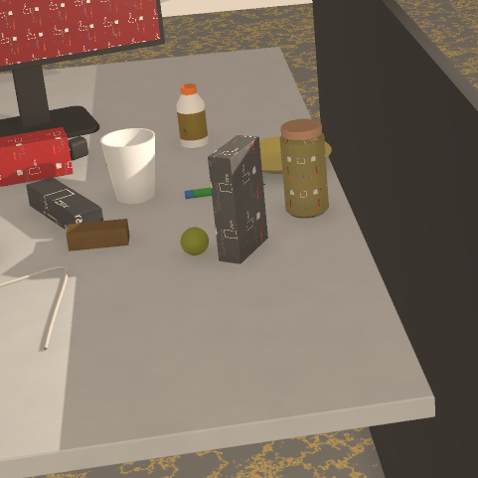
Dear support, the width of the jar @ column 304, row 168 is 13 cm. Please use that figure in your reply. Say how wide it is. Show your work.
Actual size = 13.0 cm (your figure)
No estimate is needed, so the answer is 13.0 cm.
